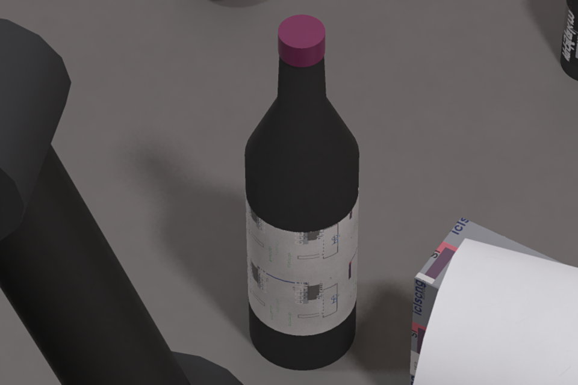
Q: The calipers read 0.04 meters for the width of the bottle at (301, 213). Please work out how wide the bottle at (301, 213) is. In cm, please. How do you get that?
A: Real span = 4.0 cm (from the question)
No estimate is needed, so the answer is 4.0 cm.
